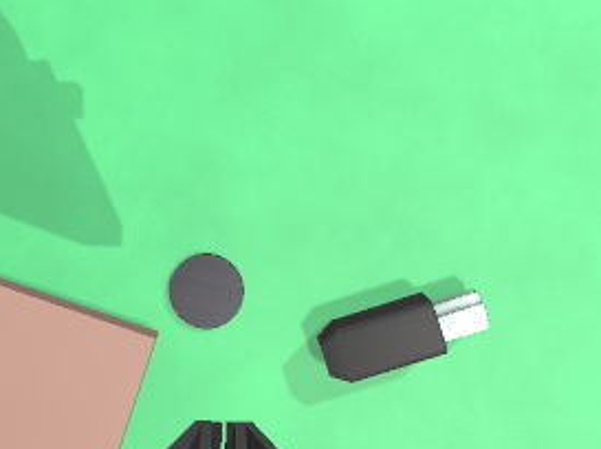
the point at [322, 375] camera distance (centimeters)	24.4
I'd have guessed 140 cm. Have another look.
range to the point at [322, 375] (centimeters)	24.4
